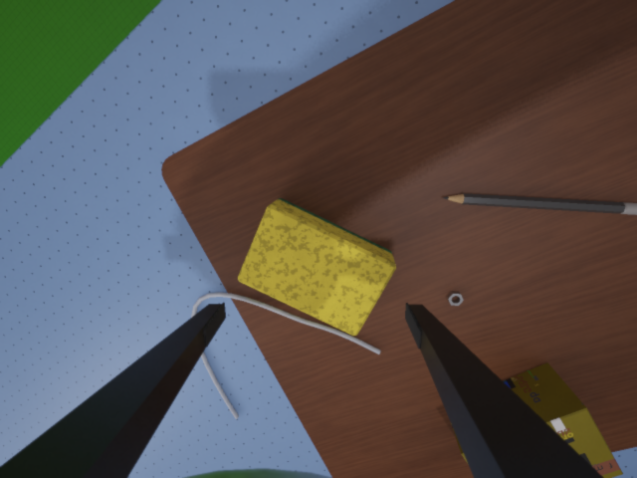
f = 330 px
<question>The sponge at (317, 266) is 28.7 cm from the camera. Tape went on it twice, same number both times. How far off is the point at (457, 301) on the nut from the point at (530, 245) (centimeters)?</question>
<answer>roughly 8.1 cm</answer>
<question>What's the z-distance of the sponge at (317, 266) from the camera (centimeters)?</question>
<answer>28.7 cm</answer>
